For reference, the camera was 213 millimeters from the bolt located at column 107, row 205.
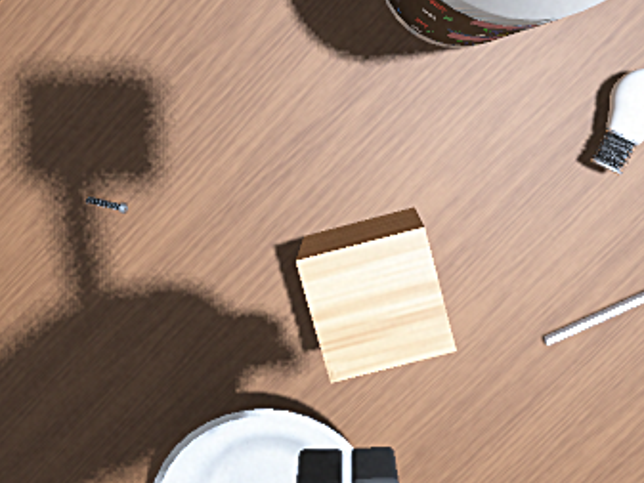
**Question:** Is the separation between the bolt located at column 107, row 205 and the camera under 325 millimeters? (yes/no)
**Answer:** yes

